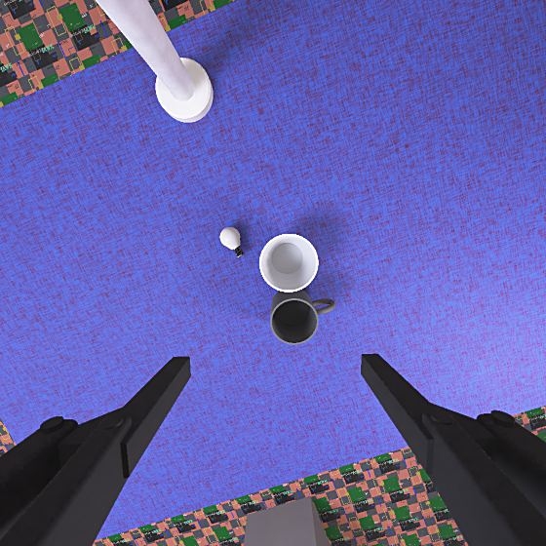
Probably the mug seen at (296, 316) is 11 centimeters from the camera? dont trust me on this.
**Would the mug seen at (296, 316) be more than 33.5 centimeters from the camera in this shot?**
yes

